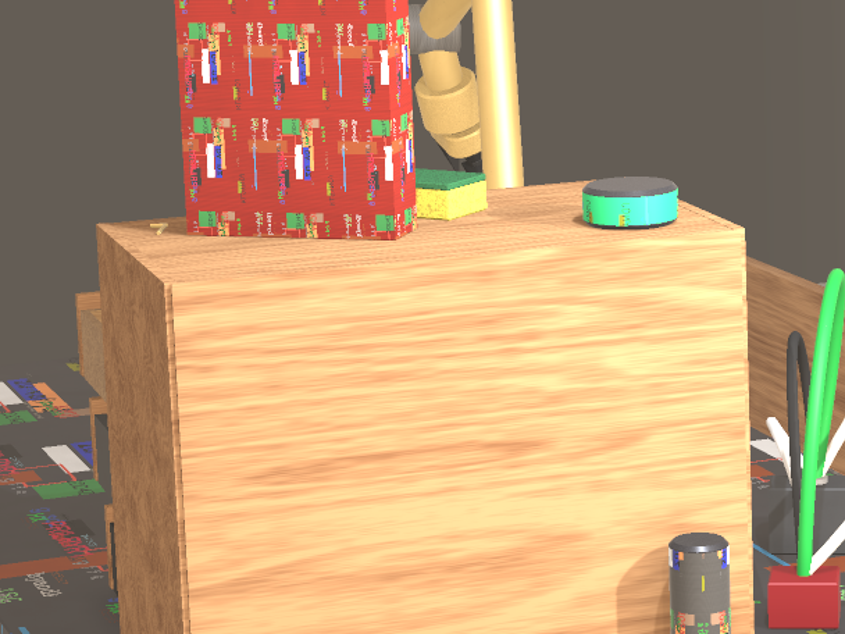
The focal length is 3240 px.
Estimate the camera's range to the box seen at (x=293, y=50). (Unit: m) The camera is 2.84 m from the box seen at (x=293, y=50).
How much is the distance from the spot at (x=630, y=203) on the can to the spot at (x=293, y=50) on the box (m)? Close to 0.32 m.
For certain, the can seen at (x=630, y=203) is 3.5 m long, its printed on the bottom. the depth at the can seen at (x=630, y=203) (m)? About 2.85 m.
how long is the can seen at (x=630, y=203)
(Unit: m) Roughly 0.08 m. The 3.5 m figure must have the wrong number or unit.
